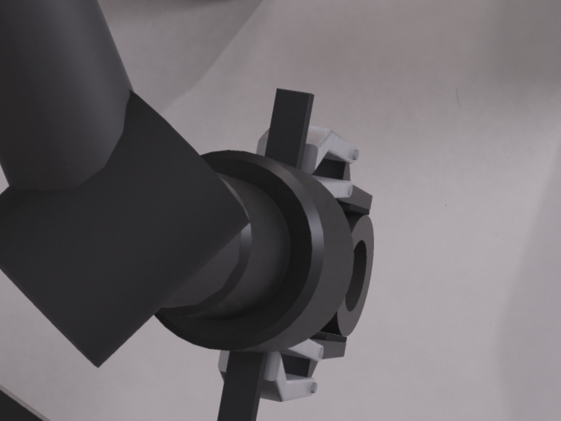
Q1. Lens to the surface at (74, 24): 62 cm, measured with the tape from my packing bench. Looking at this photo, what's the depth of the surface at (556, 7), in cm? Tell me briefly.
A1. The z-distance from the camera to the surface at (556, 7) is 106.4 cm.

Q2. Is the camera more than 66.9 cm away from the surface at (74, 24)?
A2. no

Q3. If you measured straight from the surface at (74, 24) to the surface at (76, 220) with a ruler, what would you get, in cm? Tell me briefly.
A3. As the crow flies, the surface at (74, 24) to the surface at (76, 220) is 5.3 cm.

